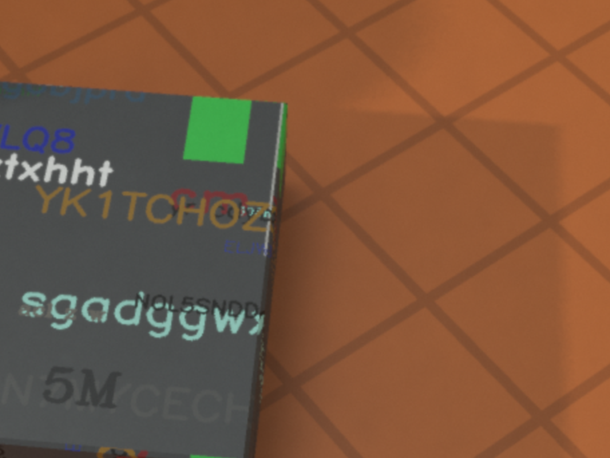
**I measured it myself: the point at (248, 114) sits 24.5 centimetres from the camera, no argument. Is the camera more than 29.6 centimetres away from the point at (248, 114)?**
no

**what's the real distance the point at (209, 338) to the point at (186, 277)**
around 1.1 centimetres

